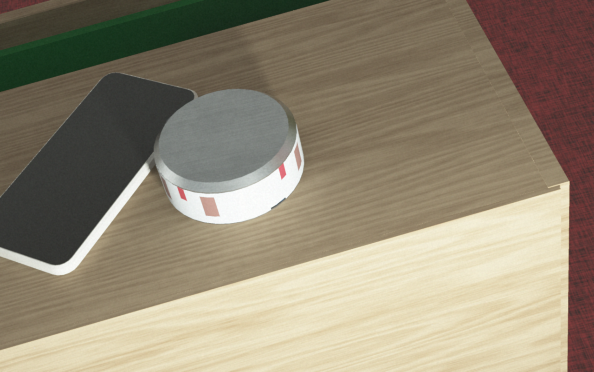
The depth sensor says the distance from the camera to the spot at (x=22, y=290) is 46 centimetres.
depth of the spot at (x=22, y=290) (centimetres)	46
